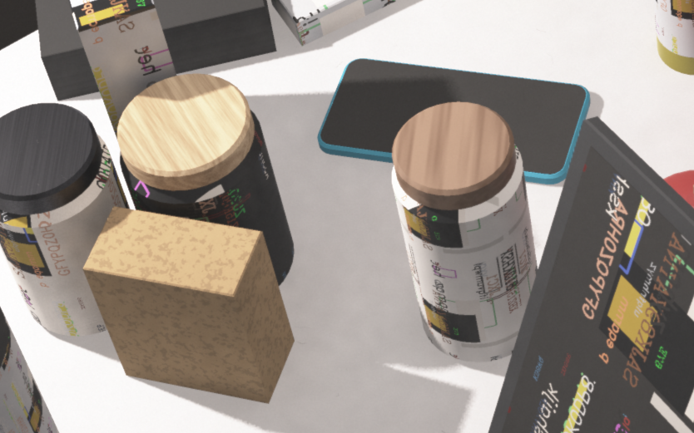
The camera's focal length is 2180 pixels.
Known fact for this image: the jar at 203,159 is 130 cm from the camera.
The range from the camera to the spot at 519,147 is 144.4 cm.
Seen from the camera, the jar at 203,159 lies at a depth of 130 cm.
